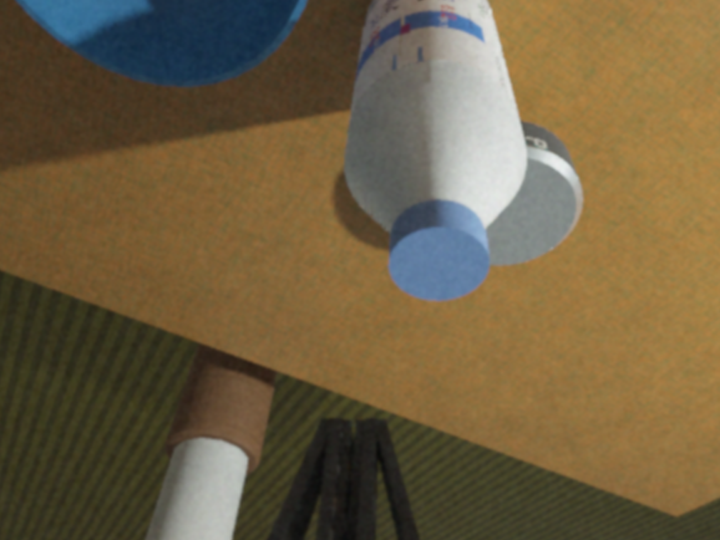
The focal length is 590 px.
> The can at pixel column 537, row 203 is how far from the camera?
12.7 inches
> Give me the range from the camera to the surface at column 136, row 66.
10.7 inches
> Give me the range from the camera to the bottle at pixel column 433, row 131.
7.3 inches
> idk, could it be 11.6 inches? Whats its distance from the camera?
7.3 inches
